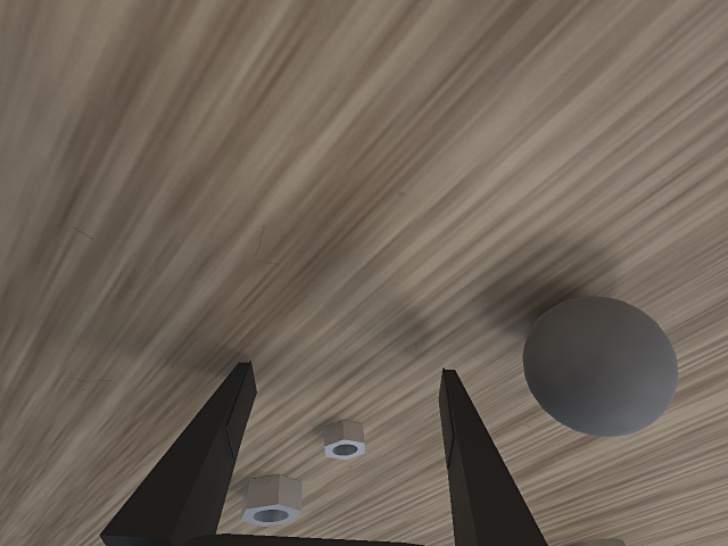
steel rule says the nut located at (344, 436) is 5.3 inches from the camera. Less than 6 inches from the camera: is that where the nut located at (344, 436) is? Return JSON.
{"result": true}
